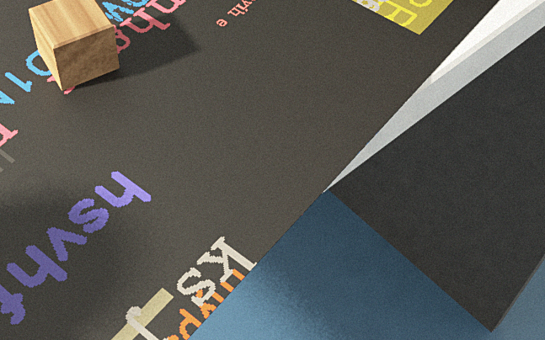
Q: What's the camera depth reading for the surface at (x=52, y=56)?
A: About 32 cm
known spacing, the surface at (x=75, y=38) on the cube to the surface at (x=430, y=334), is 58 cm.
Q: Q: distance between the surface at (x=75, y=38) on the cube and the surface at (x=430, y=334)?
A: 58 cm
